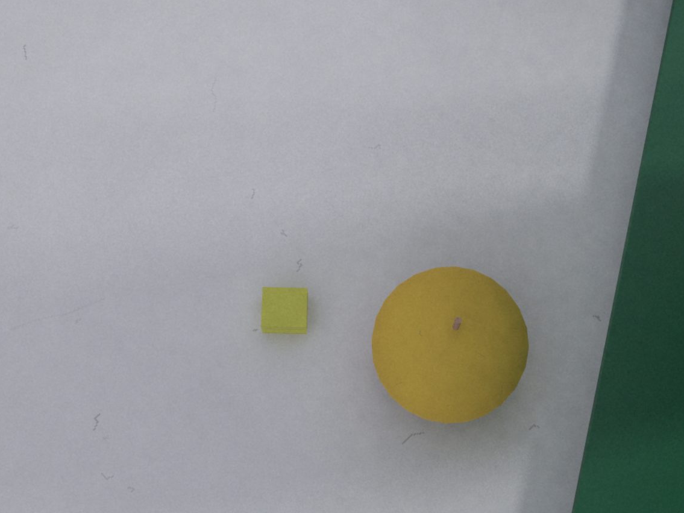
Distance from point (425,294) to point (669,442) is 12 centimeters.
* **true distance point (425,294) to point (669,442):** 12 centimeters
